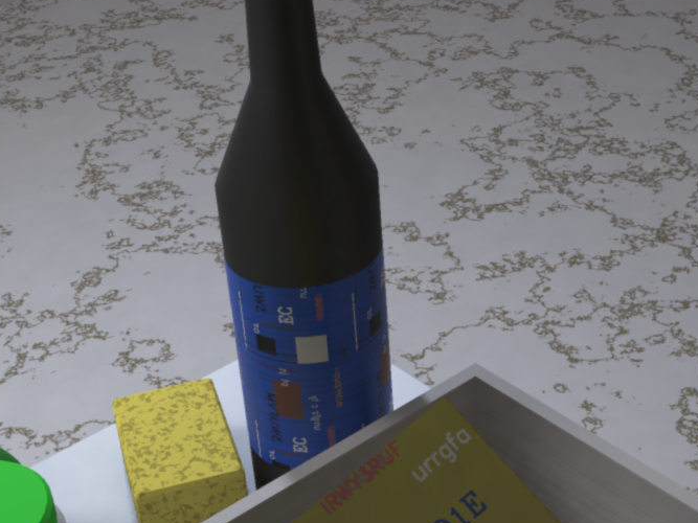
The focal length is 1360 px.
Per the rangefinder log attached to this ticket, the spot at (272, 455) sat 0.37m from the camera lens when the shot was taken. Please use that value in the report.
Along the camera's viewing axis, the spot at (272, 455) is 0.37m out.
